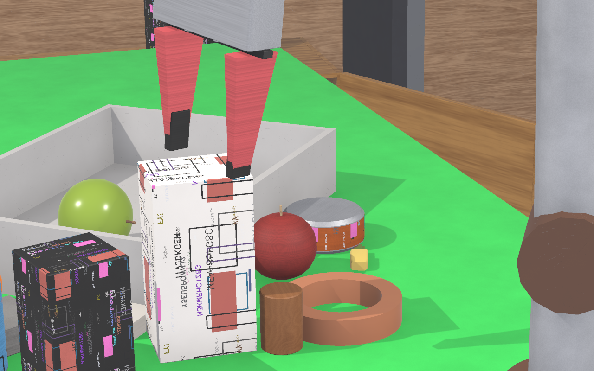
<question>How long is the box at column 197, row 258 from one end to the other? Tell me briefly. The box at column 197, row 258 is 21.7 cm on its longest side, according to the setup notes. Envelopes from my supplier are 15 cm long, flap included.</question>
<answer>It's 21.7 cm long.</answer>
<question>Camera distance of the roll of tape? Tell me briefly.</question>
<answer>151 cm.</answer>
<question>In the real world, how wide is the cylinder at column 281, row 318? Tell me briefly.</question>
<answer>4.5 cm</answer>
